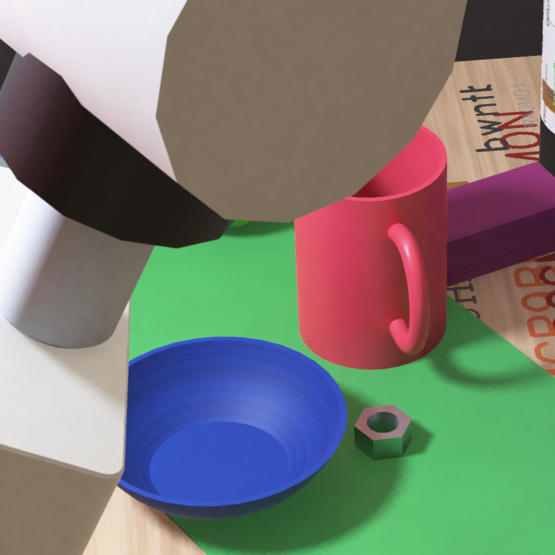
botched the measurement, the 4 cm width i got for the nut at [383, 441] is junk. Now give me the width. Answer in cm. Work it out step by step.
Depth: about 122.0 cm
Edges: (354, 434), (411, 431)
Apparent size = sqrt((411 - 354)^2 + (434 - 431)^2) = 57 px
Focal length: about 2430 px
Real size = depth * apparent size / focal length = 122.0 * 57 / 2430 = 2.9 cm
